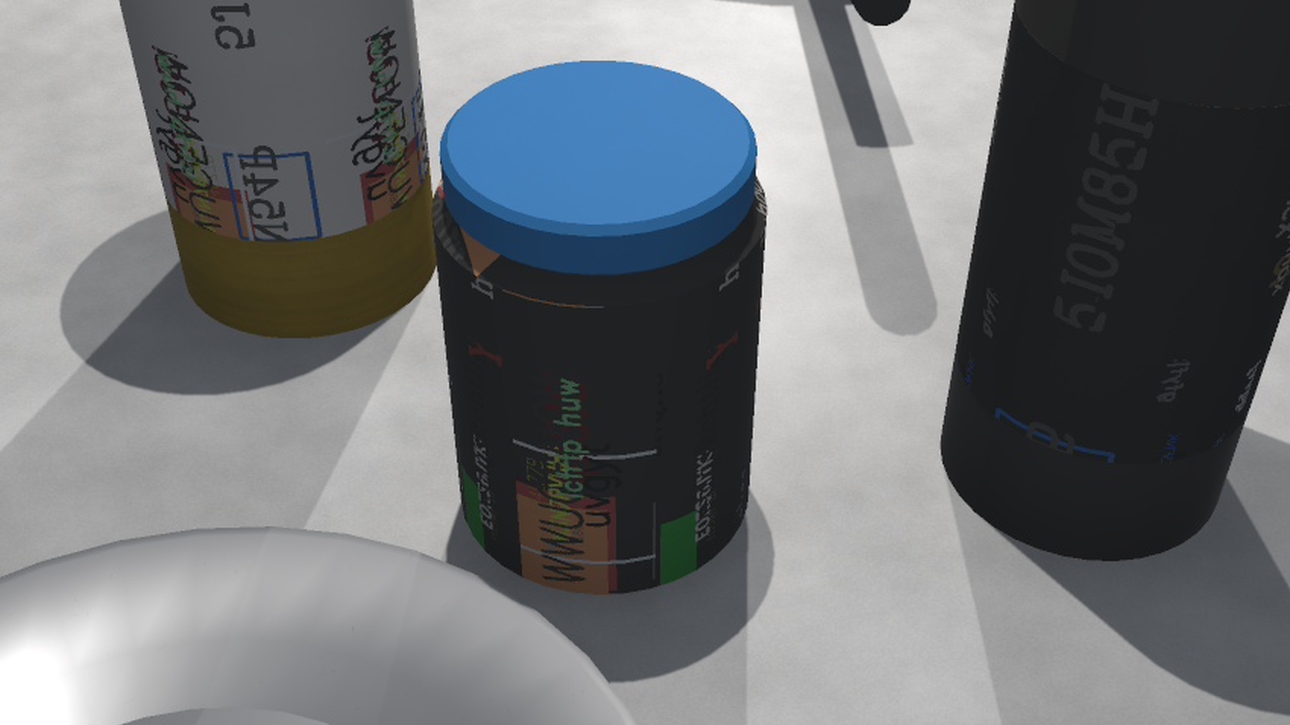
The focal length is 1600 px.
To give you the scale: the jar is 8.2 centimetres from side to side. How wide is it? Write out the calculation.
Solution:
Physical size ~ 8.2 cm (given)
No estimate is needed, so the answer is 8.2 cm.
